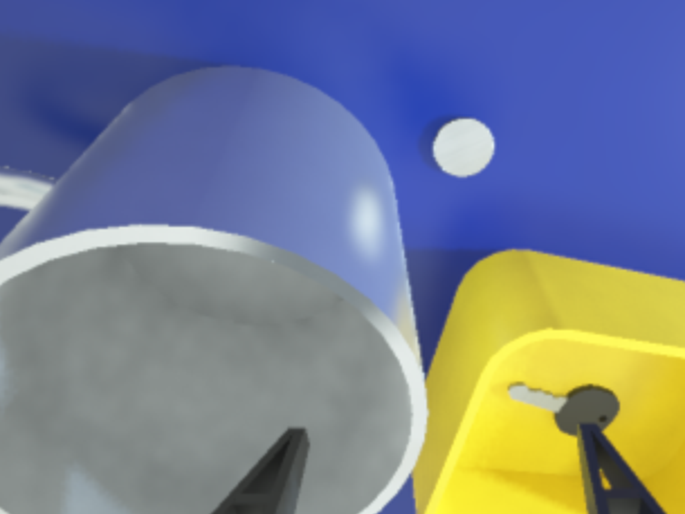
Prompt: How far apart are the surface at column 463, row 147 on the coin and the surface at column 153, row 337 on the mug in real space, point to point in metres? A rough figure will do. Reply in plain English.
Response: Straight-line distance, the surface at column 463, row 147 on the coin to the surface at column 153, row 337 on the mug: 0.11 m.

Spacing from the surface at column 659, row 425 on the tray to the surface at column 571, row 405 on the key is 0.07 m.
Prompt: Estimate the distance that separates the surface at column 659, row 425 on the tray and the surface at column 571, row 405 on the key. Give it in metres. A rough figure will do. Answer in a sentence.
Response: A string stretched from the surface at column 659, row 425 on the tray to the surface at column 571, row 405 on the key would measure 0.07 m.

